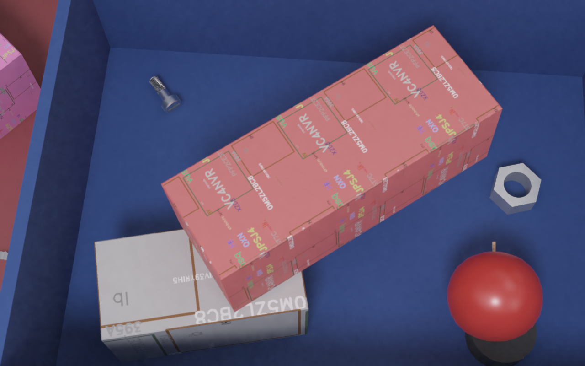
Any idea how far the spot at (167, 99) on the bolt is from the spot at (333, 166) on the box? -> roughly 0.213 metres
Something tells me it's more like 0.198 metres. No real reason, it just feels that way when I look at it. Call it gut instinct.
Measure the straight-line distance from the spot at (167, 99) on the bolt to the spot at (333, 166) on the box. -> roughly 0.213 metres
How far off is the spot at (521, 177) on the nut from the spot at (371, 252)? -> roughly 0.128 metres
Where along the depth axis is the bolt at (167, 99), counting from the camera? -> roughly 0.711 metres
